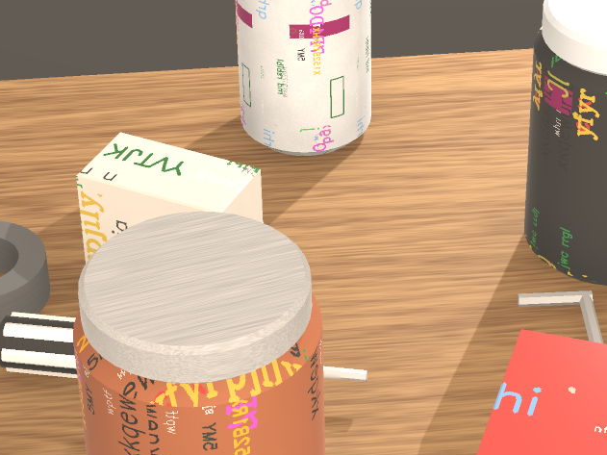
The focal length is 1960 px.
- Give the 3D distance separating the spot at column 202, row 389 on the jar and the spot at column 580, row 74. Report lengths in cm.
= 23.9
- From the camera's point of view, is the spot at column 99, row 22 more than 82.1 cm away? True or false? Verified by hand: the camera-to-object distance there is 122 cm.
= True.
